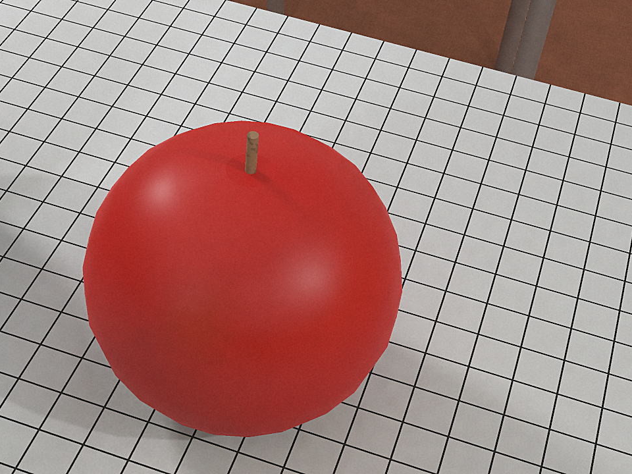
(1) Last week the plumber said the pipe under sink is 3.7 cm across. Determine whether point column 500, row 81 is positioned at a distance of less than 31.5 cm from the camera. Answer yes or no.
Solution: No.
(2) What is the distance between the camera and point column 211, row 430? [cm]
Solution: 25.8 cm.
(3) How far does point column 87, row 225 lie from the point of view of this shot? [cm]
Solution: 32.9 cm.
